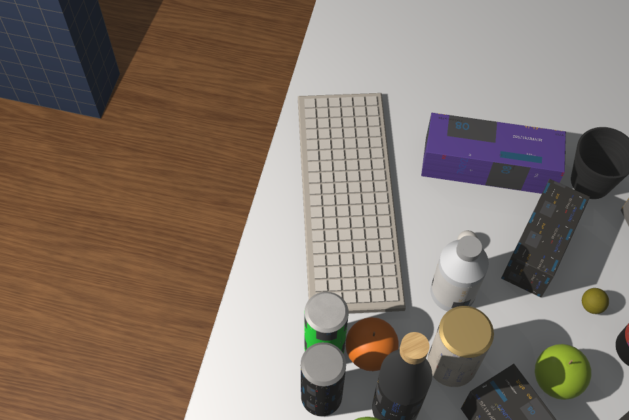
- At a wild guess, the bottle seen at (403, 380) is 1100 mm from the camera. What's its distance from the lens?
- approximately 964 mm
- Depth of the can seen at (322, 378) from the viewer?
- approximately 1000 mm
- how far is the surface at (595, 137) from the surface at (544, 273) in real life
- approximately 239 mm
